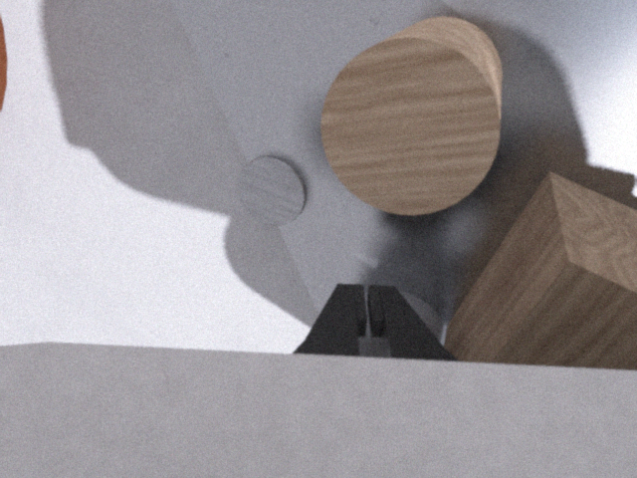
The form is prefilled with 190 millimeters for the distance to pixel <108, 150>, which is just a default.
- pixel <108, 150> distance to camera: 144 millimeters
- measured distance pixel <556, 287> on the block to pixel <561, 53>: 49 millimeters
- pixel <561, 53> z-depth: 97 millimeters
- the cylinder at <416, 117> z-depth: 71 millimeters
